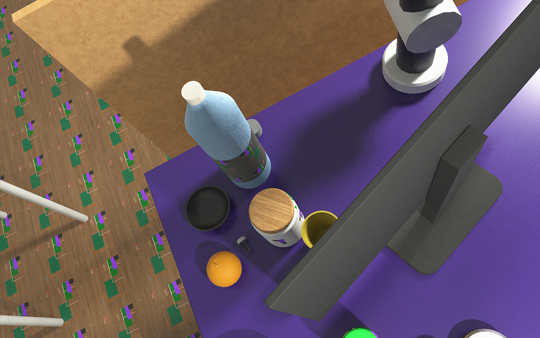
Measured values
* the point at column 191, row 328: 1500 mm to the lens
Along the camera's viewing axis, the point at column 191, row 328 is 1500 mm out.
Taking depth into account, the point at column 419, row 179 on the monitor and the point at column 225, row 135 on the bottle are 302 mm apart.
